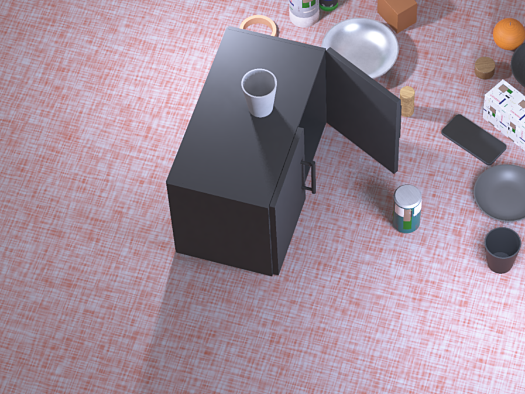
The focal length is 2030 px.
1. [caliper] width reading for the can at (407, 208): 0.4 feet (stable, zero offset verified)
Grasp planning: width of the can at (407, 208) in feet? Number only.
0.4
